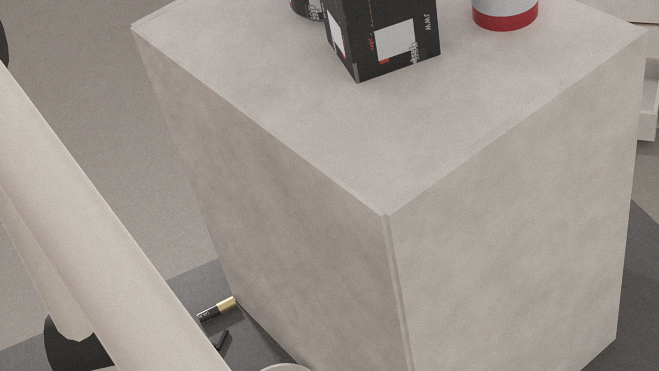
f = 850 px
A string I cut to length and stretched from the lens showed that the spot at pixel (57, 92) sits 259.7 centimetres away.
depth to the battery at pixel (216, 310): 93.1 centimetres
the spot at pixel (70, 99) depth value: 255.6 centimetres
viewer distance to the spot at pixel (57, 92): 259.7 centimetres
